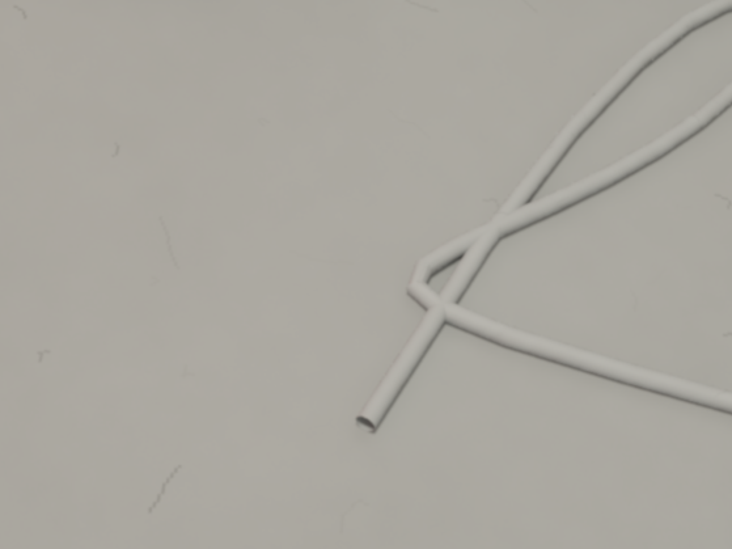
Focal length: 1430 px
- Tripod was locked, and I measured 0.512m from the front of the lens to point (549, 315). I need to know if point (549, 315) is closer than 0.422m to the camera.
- No.
